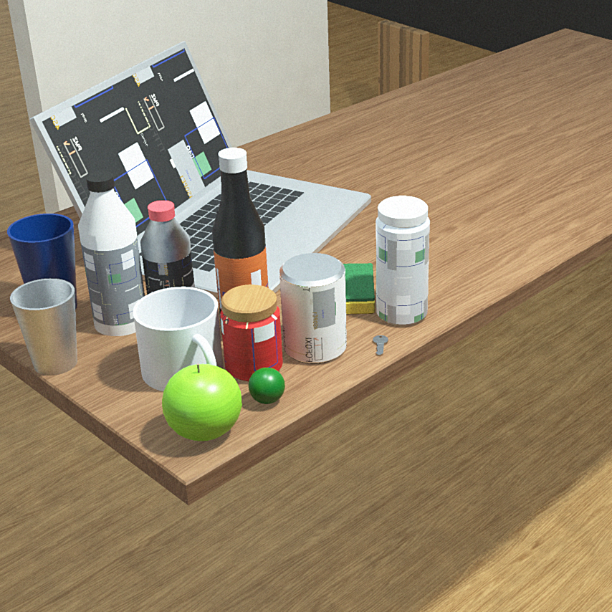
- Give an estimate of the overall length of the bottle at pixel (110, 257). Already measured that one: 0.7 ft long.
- 0.7 ft.
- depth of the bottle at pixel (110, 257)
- It's 4.4 ft away.
